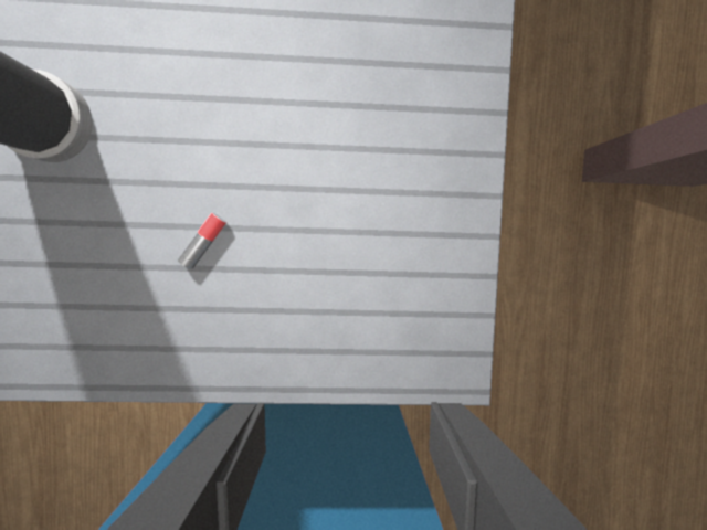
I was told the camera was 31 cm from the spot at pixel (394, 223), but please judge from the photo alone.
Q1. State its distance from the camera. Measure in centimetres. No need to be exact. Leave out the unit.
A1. 36

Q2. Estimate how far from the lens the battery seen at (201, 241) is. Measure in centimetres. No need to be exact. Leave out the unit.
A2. 34

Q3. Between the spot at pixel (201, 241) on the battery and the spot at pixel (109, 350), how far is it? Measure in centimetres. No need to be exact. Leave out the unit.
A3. 17

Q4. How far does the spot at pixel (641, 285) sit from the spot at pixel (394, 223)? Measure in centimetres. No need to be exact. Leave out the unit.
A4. 154

